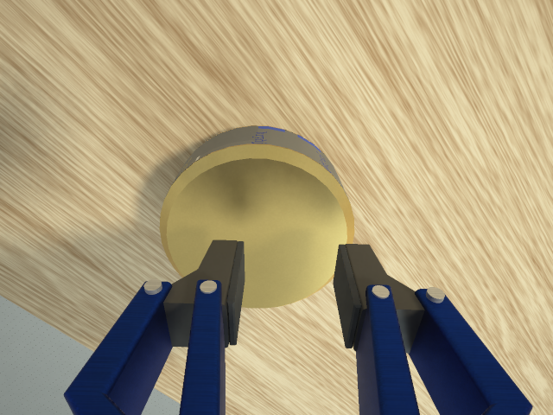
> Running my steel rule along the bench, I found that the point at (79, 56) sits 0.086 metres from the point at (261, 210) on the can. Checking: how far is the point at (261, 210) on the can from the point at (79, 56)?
Using the given value, 0.086 metres.
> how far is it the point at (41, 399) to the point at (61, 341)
0.336 metres
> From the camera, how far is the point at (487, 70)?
0.125 metres.
